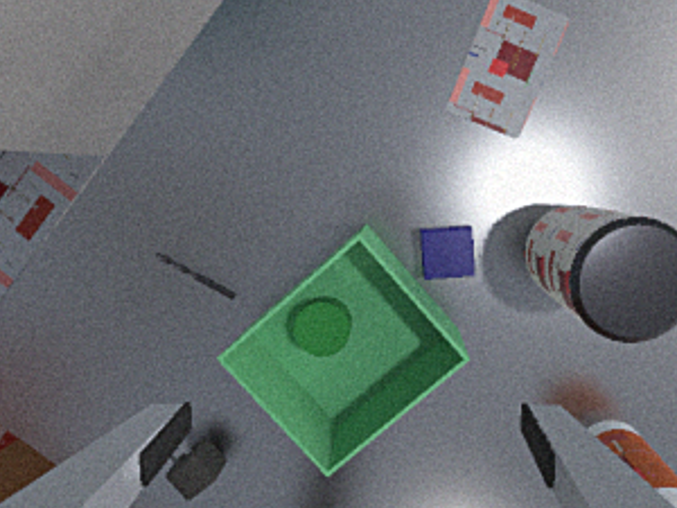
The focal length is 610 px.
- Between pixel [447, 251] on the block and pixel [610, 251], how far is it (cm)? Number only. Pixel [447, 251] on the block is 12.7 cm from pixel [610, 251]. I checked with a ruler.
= 12.7
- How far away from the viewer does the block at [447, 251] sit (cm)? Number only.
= 40.9
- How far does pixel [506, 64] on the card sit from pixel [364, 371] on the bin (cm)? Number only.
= 23.5
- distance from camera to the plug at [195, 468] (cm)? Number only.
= 43.1
